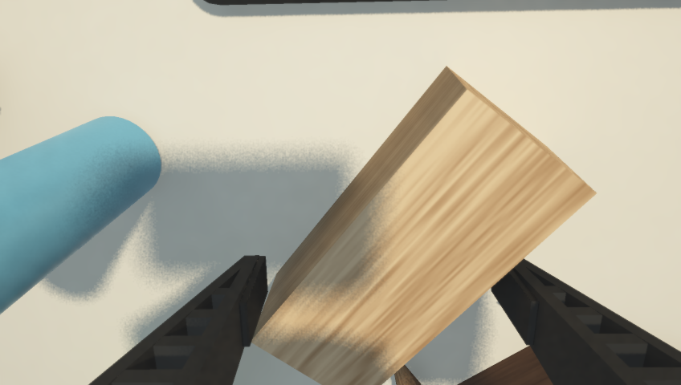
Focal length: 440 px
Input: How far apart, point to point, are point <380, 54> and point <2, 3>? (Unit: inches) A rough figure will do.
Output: 4 inches
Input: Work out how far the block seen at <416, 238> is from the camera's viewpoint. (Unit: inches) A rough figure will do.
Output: 4 inches
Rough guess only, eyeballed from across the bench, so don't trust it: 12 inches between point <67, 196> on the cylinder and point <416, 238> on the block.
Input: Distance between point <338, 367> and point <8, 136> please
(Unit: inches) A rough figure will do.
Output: 5 inches
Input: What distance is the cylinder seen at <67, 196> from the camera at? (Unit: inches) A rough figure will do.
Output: 4 inches
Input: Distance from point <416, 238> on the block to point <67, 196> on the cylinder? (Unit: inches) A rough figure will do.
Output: 3 inches
